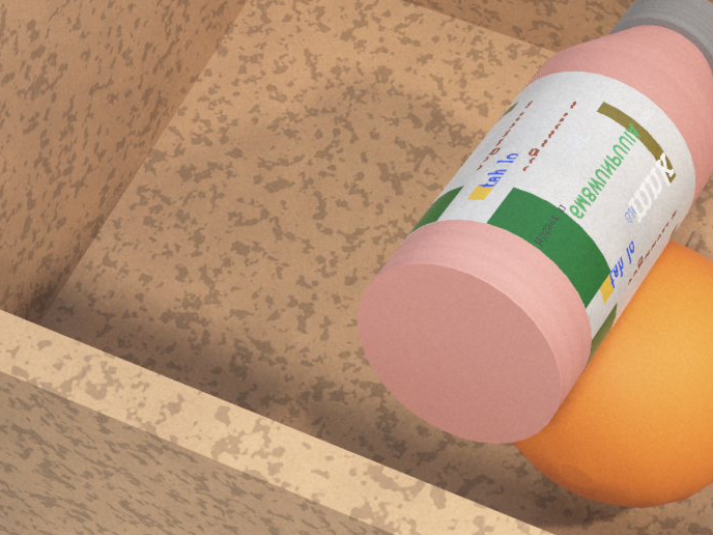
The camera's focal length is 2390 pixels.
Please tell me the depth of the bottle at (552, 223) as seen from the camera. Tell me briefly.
Around 474 mm.

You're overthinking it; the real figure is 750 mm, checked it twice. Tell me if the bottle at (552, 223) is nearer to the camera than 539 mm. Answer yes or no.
No

